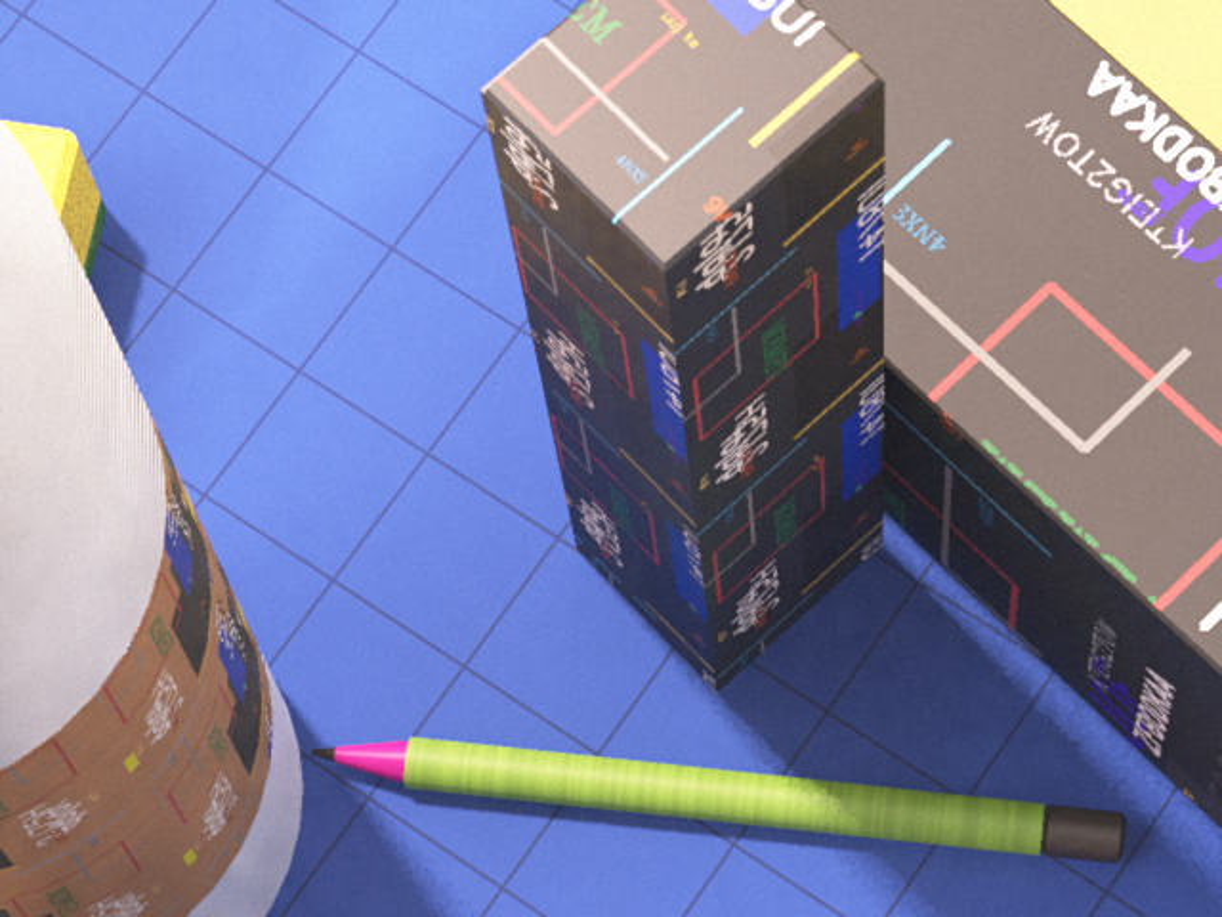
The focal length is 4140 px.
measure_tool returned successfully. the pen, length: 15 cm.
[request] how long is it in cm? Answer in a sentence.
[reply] The stated value is 15cm.
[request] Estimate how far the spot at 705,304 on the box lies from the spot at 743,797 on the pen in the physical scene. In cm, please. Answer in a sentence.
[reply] I get 17.4cm.
